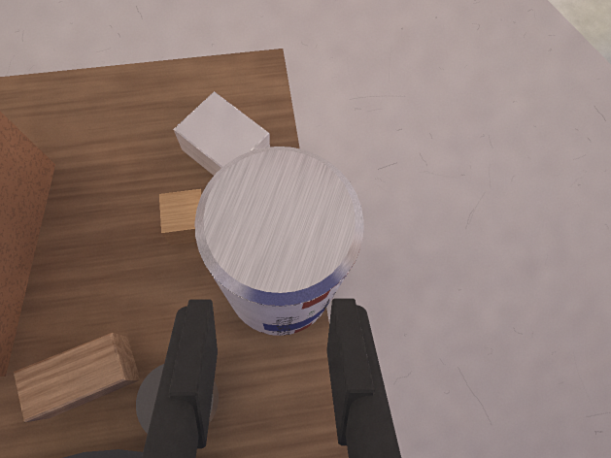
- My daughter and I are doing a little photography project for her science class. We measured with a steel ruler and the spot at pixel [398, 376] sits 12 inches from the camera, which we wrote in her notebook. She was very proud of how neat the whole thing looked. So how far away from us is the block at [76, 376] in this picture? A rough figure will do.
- The block at [76, 376] sits 10 inches from the camera.
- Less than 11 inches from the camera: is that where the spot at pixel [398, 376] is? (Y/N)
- N
